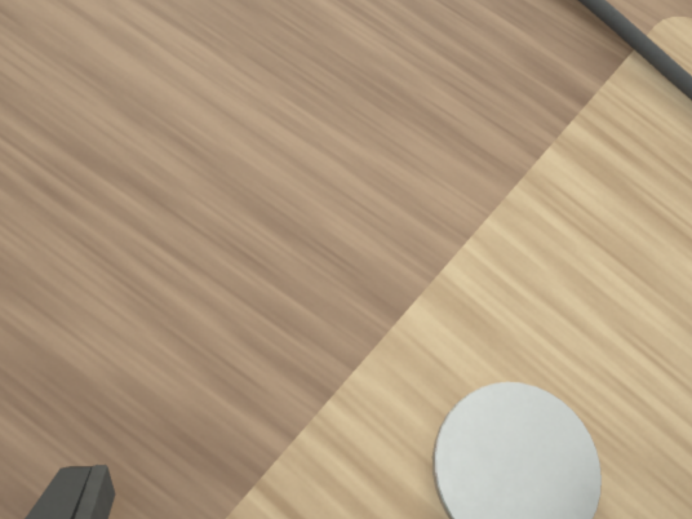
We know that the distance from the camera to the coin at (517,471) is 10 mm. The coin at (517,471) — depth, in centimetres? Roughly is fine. Roughly 10 centimeters. The 10 mm figure must have the wrong number or unit.
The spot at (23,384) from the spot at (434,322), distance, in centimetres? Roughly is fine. Approximately 6 centimeters
